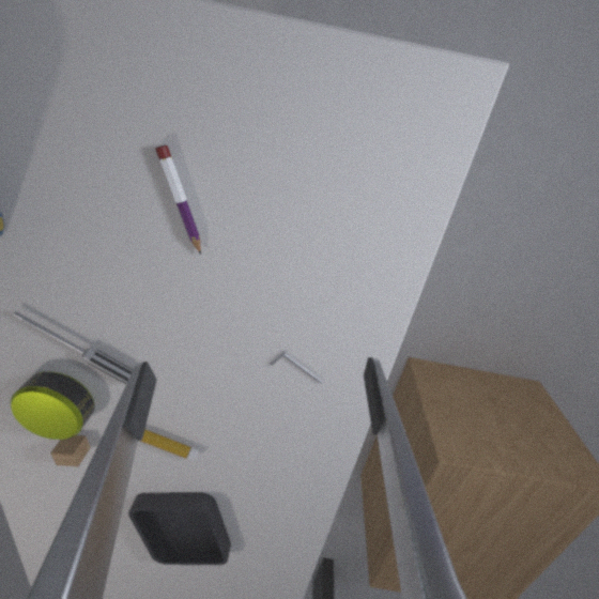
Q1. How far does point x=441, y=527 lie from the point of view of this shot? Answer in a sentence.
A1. That's 123.1 cm.

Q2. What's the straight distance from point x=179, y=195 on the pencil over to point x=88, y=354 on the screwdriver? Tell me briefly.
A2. Roughly 21.9 cm.

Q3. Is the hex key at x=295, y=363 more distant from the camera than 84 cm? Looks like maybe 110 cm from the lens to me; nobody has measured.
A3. No.

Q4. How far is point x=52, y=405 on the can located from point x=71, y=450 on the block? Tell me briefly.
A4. Looks like 8.9 cm.

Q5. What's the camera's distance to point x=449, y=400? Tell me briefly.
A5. Estimated at 131.7 cm.

